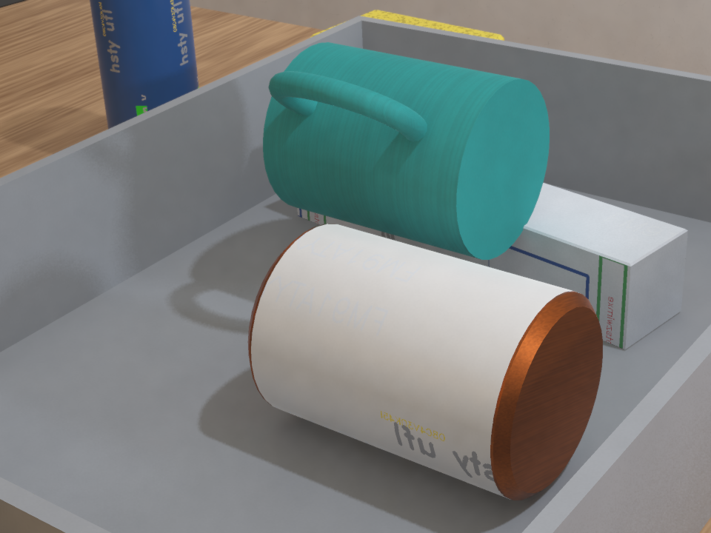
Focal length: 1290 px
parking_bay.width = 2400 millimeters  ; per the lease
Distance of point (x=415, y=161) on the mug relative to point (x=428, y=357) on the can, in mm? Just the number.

105

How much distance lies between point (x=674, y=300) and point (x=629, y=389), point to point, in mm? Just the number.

61

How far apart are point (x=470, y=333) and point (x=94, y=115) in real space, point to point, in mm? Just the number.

454

